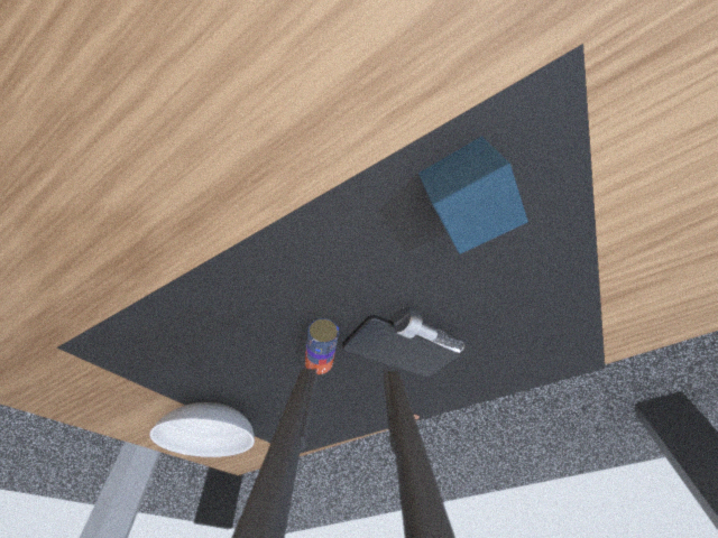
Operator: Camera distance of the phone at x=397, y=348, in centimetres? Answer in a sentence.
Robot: The phone at x=397, y=348 is at a depth of 37.2 cm.
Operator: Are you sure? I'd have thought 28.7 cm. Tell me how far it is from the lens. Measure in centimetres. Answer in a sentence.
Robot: Along the camera's viewing axis, the phone at x=397, y=348 is 37.2 cm out.
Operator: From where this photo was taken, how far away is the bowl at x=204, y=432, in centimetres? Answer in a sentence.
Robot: Along the camera's viewing axis, the bowl at x=204, y=432 is 49.4 cm out.
